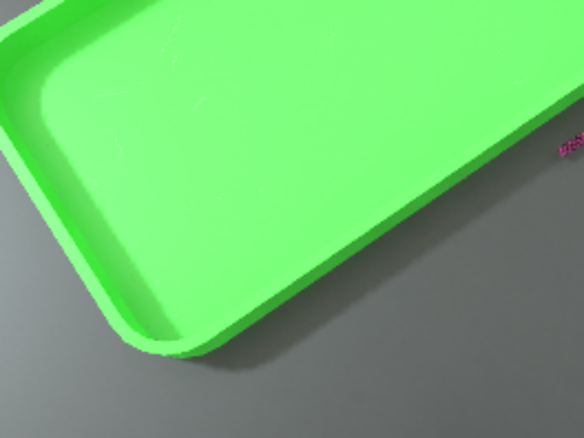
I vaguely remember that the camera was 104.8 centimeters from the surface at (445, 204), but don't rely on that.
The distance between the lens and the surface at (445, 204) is 23 centimeters.
